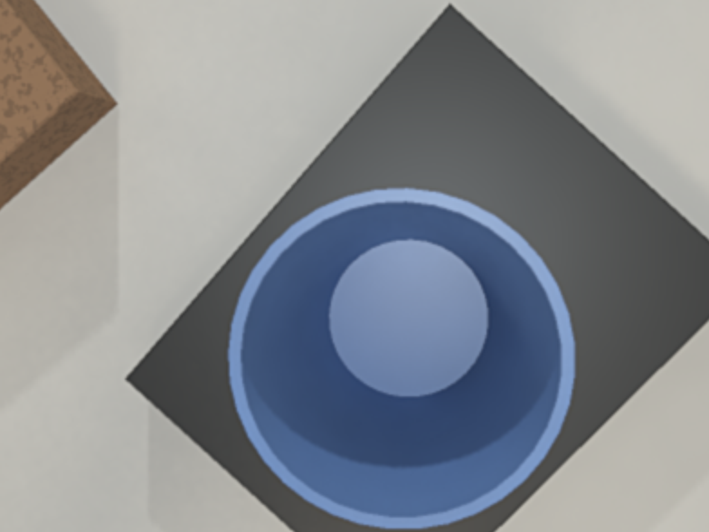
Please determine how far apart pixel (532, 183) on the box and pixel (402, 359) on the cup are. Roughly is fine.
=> Estimated: 7 cm.
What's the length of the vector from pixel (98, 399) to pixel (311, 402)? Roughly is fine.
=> They're about 12 cm apart.
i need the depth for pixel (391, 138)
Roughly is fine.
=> Roughly 30 cm.
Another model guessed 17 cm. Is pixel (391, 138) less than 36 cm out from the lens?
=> Yep.
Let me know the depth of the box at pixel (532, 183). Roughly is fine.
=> That's 30 cm.
